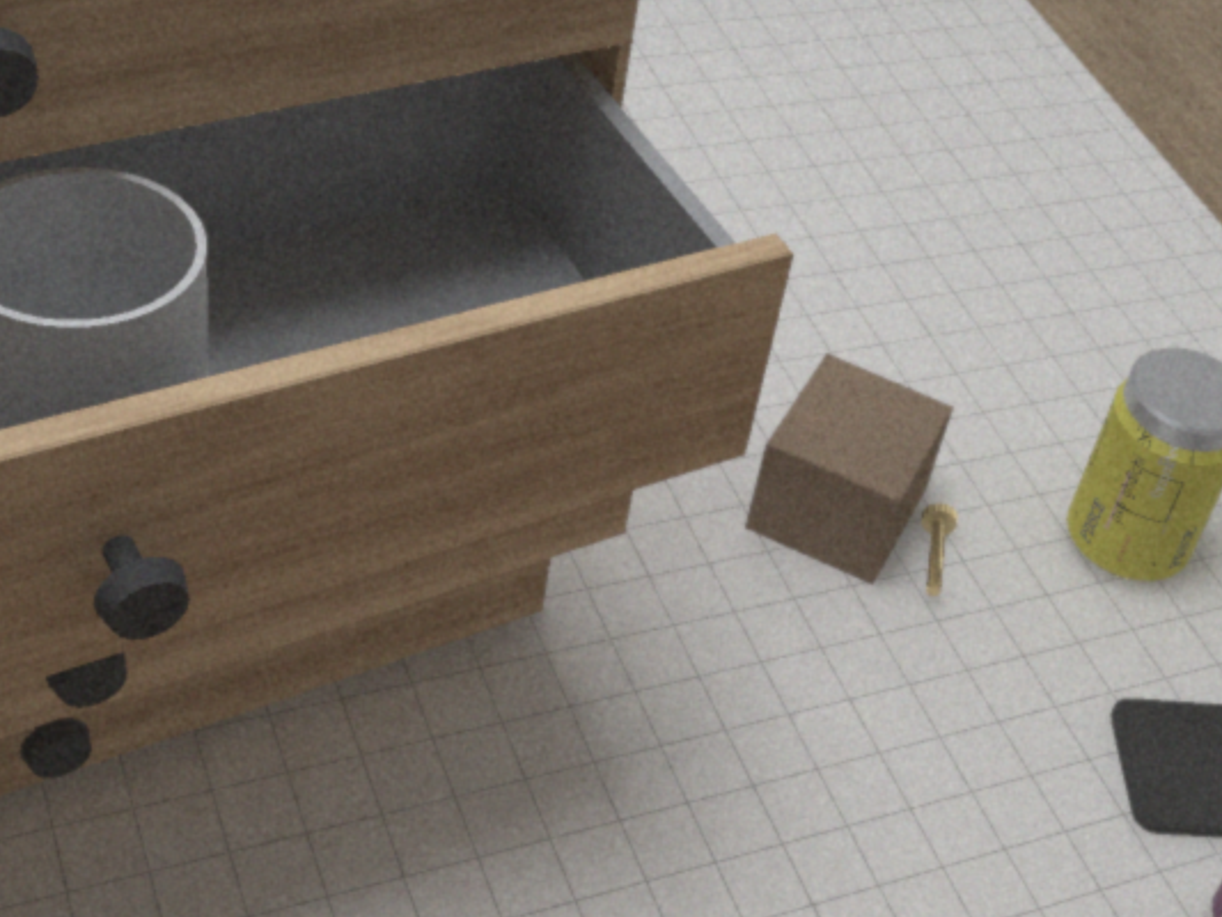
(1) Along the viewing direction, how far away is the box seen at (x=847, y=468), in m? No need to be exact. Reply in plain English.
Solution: It's about 1 meter away.
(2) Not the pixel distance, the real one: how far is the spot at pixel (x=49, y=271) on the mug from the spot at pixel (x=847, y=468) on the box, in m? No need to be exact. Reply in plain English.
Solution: Around 0.43 meters.
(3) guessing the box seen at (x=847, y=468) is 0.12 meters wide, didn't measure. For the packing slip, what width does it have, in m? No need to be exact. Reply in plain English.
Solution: I'd put it at 0.08 meters.
